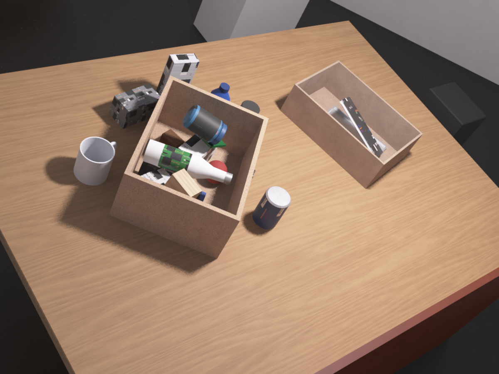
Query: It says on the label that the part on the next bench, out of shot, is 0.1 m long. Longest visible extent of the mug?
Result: Approx. 0.13 m.
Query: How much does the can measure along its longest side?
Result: Approx. 0.12 m.
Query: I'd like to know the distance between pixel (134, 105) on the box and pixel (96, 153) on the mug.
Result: Approx. 0.19 m.
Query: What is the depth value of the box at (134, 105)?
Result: Approx. 1.94 m.
